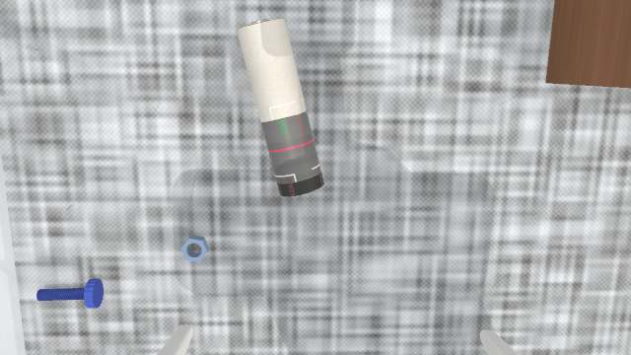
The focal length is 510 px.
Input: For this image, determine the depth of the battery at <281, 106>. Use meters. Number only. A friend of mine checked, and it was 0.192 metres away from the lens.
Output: 0.192
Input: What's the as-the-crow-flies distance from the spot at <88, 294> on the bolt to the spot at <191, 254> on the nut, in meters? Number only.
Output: 0.045
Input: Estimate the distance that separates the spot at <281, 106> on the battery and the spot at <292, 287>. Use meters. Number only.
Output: 0.084
